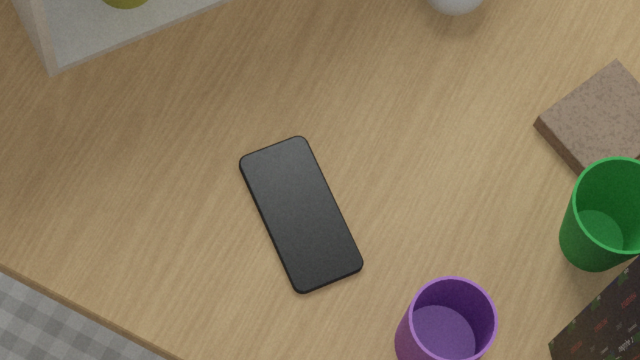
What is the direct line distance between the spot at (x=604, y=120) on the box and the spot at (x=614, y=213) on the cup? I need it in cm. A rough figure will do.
9
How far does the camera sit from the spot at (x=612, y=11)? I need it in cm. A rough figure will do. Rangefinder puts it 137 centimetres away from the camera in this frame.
137
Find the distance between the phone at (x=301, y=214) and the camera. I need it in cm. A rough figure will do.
126
